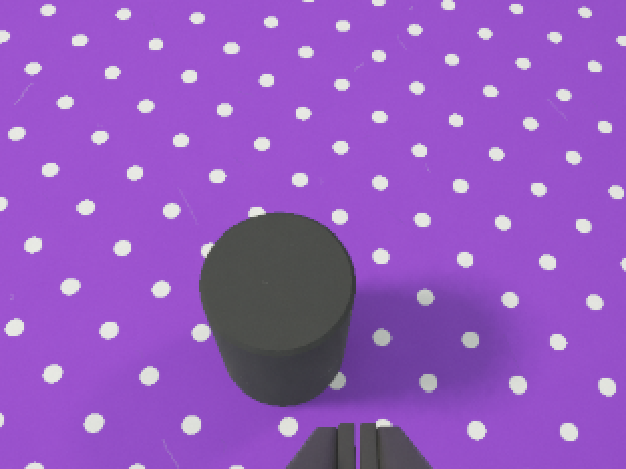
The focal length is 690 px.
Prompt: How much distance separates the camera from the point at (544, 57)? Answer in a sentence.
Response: It's 33.9 cm away.

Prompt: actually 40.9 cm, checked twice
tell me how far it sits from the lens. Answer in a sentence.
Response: The answer is 40.9 cm.

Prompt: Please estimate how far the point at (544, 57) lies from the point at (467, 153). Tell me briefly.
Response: 8.8 cm

